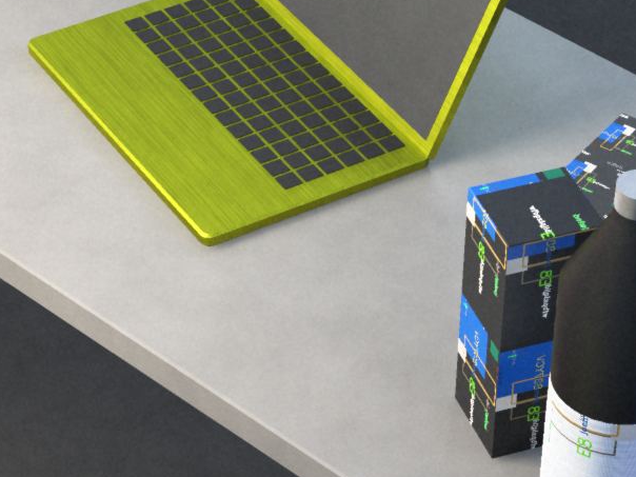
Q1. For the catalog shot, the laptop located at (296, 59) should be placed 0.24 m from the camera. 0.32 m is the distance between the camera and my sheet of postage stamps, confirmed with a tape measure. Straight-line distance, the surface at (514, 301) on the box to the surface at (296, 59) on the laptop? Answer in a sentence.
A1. The 3D distance between the surface at (514, 301) on the box and the surface at (296, 59) on the laptop comes to 0.5 m.

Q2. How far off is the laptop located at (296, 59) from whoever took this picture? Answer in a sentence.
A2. Measured from the camera, the laptop located at (296, 59) is 2.25 m away.

